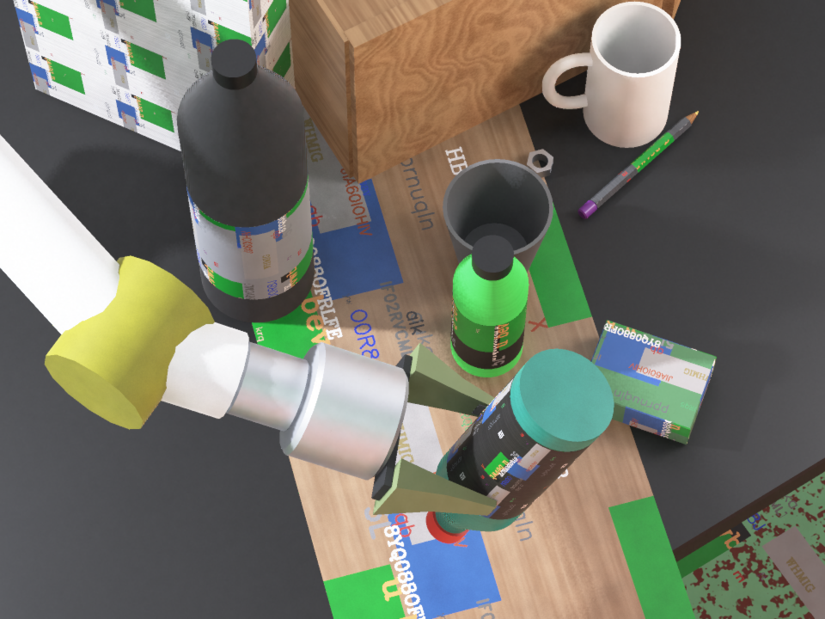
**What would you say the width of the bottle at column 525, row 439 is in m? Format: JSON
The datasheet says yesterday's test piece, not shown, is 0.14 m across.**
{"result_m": 0.06}

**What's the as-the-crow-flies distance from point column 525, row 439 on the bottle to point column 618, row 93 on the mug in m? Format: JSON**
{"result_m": 0.44}

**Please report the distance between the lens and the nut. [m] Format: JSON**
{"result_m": 2.01}

